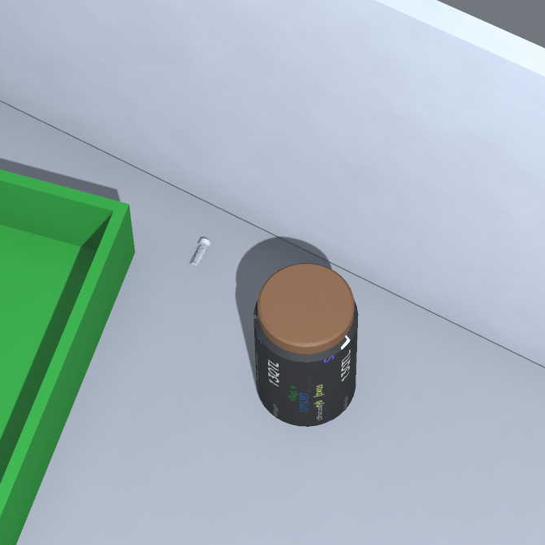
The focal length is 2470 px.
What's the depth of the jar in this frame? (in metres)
1.81 m
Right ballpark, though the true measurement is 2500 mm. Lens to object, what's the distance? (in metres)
2.5 m
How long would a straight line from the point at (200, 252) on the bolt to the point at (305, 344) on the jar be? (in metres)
0.3 m
